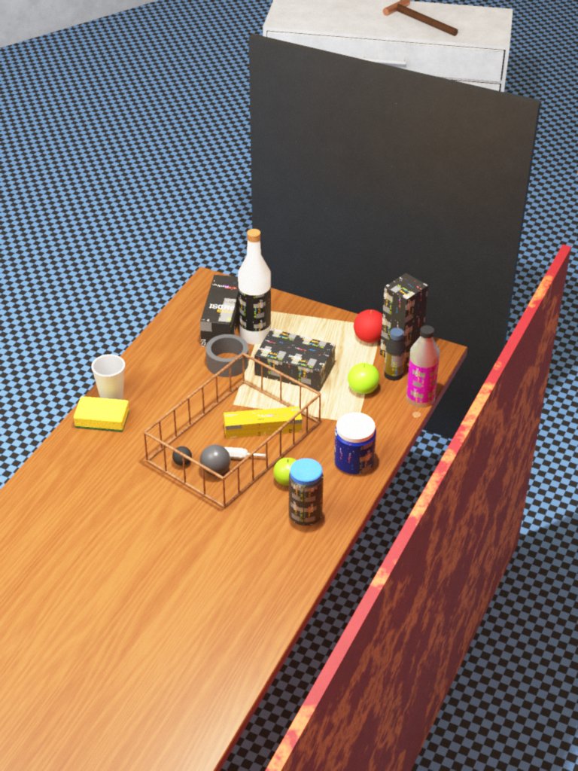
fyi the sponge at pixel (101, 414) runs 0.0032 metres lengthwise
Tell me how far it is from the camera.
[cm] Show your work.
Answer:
0.0032 metres can't be right, so I'll go by the picture.
Actual span ≈ 11.7 cm
Endpoints: (75, 412), (127, 416)
Span in pixels = sqrt((127 - 75)^2 + (416 - 412)^2) = 52 px
Focal length ≈ 1310 px
Depth = focal length * actual span / span in pixels = 1310 * 11.7 / 52 = 294.7 cm
